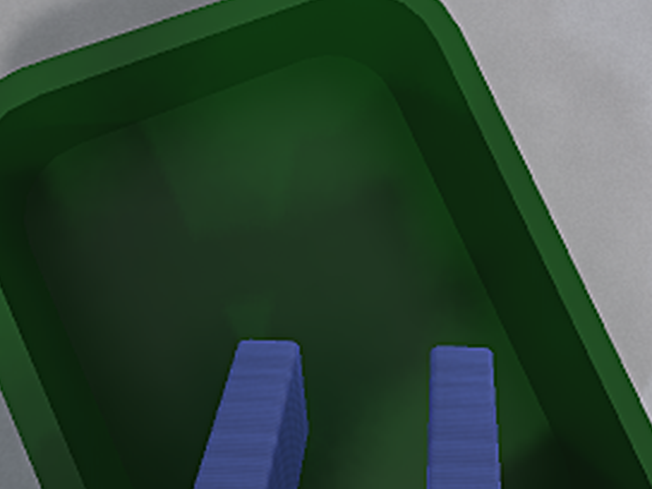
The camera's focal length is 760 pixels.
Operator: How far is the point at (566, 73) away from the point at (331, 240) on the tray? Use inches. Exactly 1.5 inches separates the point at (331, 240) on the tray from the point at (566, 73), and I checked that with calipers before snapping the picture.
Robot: 1.5 inches
